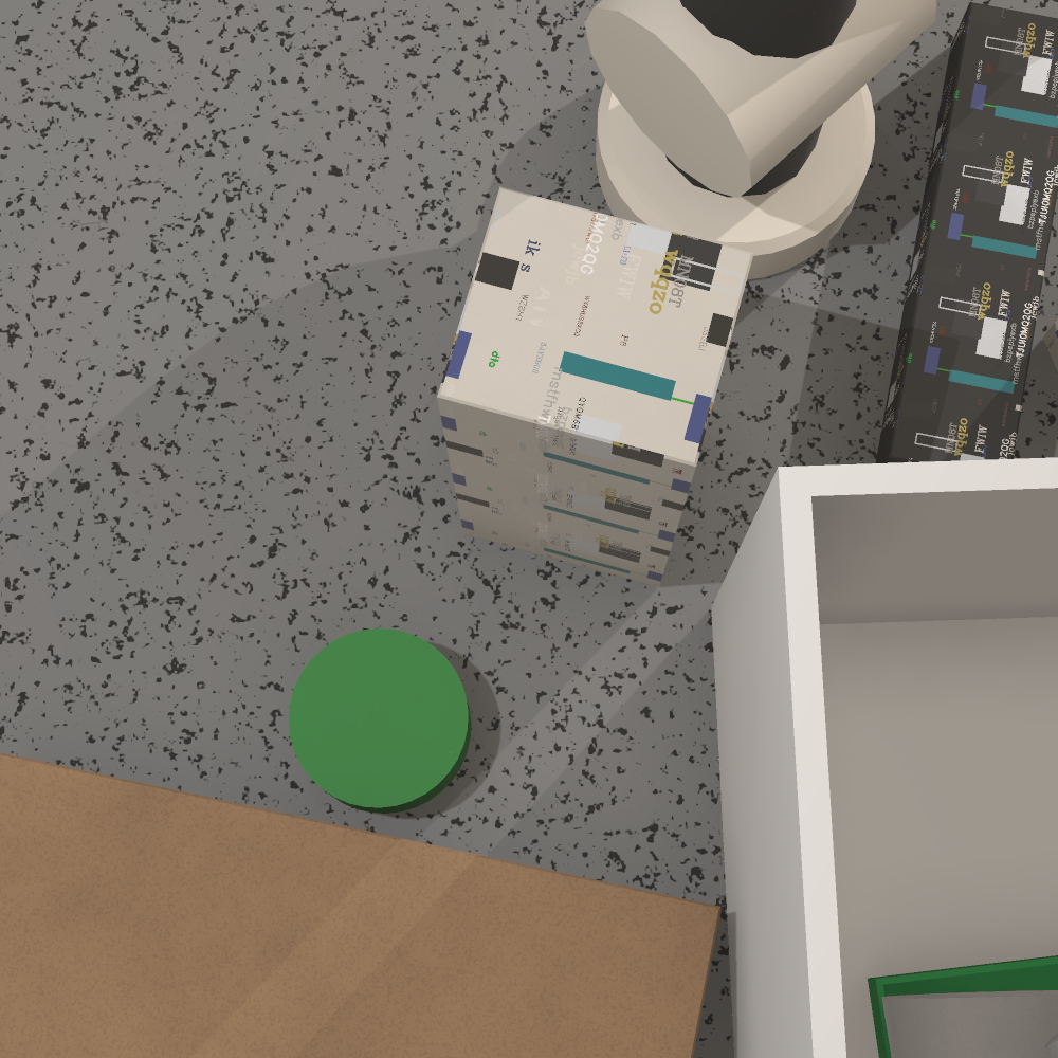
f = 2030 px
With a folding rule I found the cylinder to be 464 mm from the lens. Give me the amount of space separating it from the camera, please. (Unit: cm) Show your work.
Distance = 46.4 cm (as stated)
No estimate is needed, so the answer is 46.4 cm.
